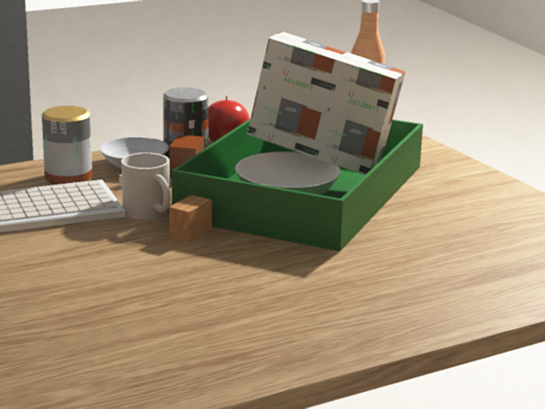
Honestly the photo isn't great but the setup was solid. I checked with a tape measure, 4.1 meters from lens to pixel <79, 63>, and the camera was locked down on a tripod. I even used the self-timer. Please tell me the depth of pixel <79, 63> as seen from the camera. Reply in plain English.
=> Seen from the camera, pixel <79, 63> lies at a depth of 4.1 meters.
